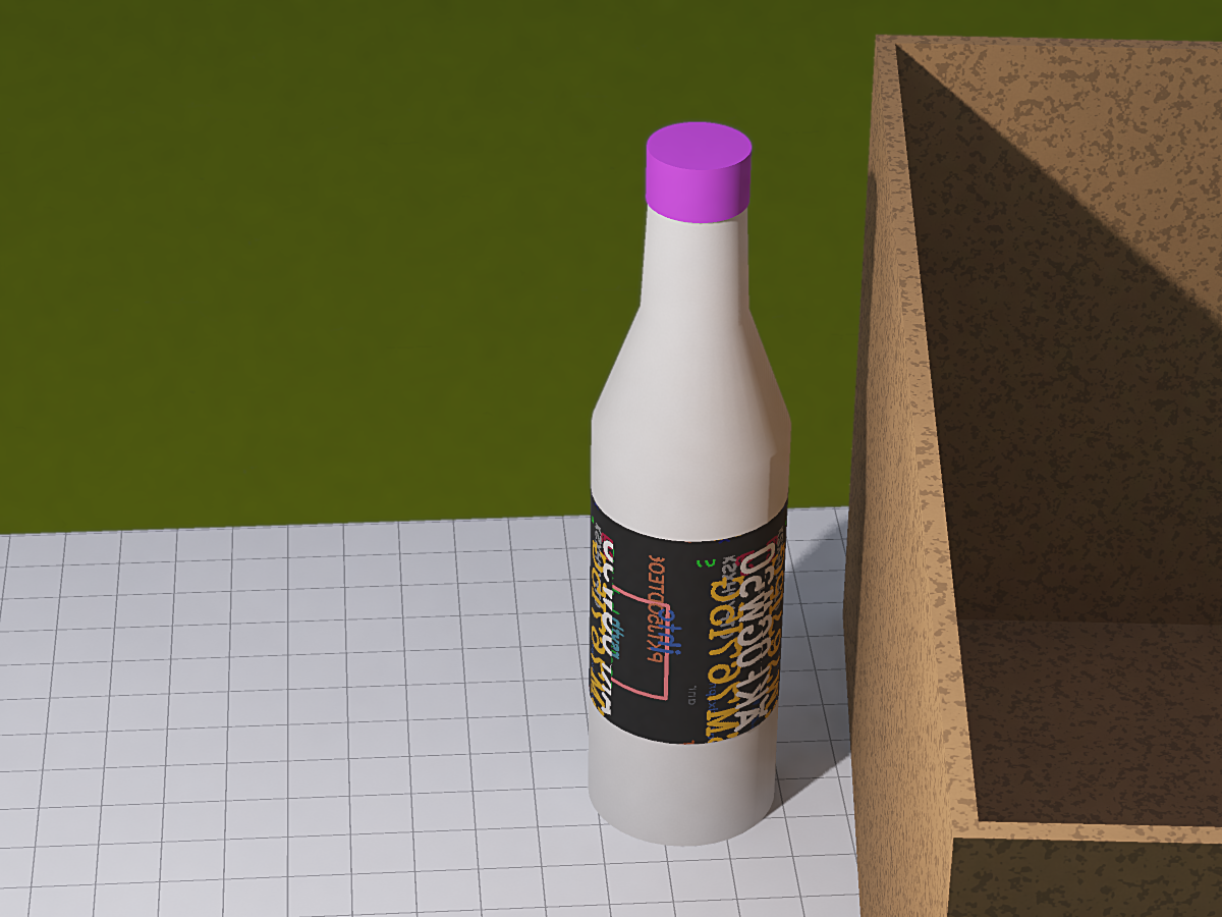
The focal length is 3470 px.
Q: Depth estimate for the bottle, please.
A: 102.7 cm
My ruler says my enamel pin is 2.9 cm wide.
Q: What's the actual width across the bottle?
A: 5.9 cm
